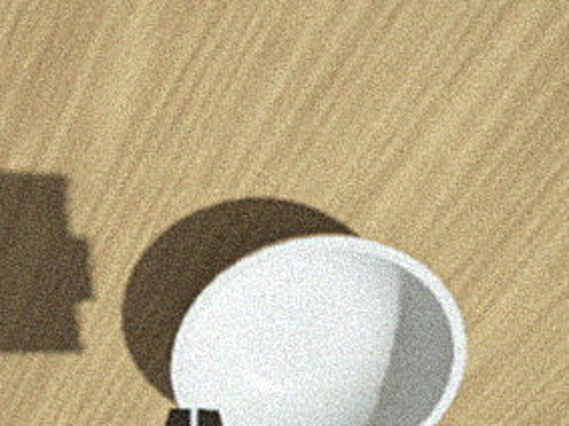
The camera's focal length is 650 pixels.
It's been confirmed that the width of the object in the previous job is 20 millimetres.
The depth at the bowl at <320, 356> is 201 millimetres.
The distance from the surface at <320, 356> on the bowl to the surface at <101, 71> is 106 millimetres.
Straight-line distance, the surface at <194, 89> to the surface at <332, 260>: 61 millimetres.
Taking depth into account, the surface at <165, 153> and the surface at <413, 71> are 68 millimetres apart.
